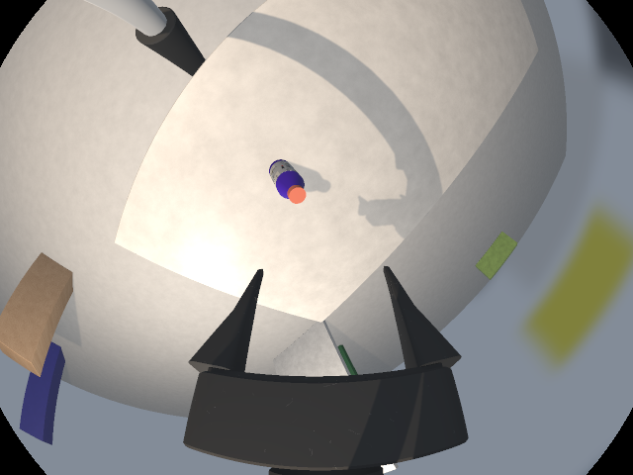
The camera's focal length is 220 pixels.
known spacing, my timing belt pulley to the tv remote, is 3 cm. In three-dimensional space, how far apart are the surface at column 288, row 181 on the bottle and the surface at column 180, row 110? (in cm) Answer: 28 cm
